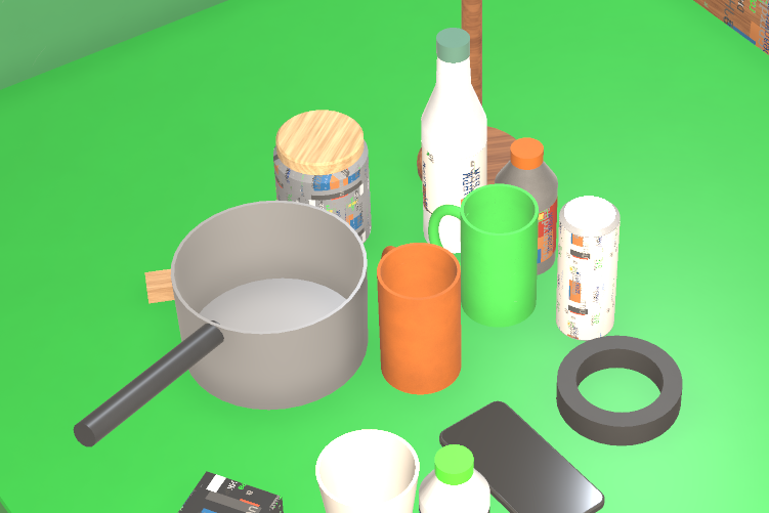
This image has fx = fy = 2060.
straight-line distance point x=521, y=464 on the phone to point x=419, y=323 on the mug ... 0.15 m.
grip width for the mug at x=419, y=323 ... 0.07 m.
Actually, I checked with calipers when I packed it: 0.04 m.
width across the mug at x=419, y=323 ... 0.04 m.
